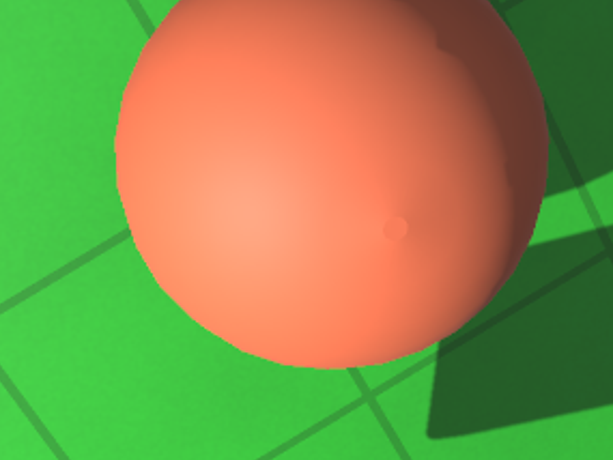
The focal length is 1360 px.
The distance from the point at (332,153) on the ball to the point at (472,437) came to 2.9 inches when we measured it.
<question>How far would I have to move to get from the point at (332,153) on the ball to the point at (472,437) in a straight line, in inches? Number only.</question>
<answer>2.9</answer>
